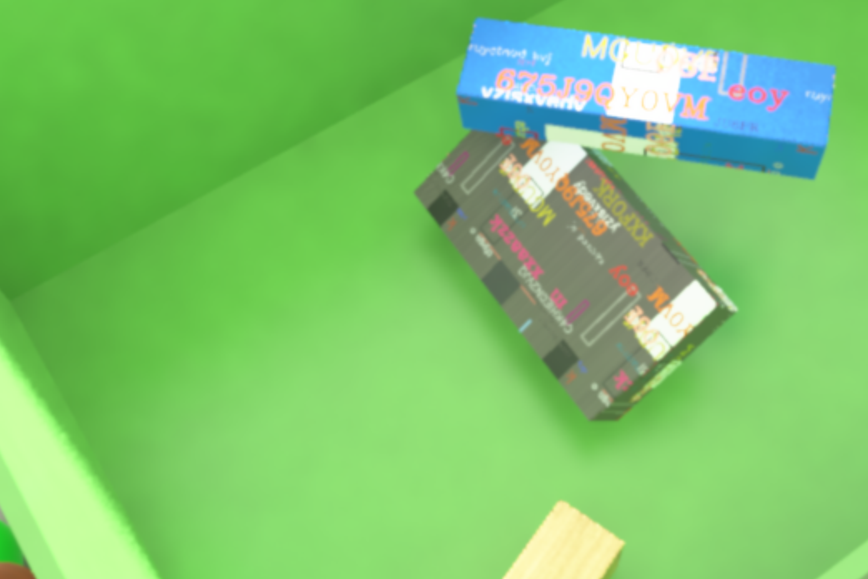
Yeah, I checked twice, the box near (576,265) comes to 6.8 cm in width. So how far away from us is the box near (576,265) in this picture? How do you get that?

Actual size ≈ 6.8 cm (from the question)
Opposite edges: (504, 310), (637, 194)
Apparent size = √((637 − 504)² + (310 − 194)²) = 176 px
Focal length ≈ 1160 px
Depth = focal length × actual size ÷ apparent size = 1160 × 6.8 ÷ 176 = 44.8 cm
